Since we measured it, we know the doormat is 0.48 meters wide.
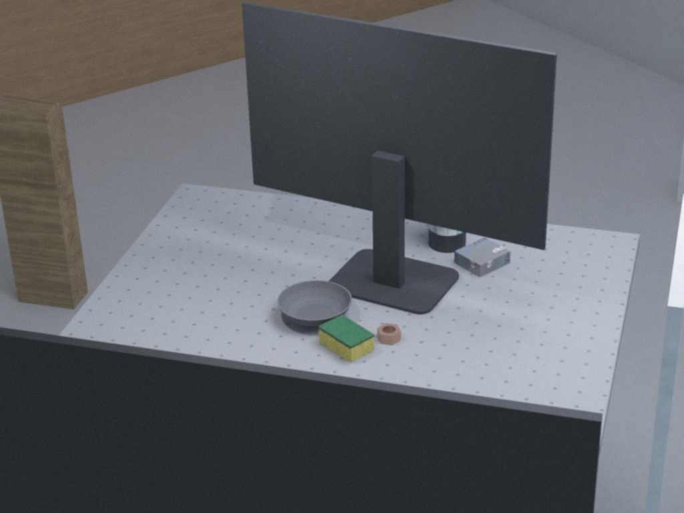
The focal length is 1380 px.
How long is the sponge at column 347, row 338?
0.1 meters
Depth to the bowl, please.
2.59 meters
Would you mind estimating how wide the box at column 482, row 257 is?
0.09 meters
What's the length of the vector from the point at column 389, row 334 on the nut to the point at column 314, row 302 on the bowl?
0.19 meters
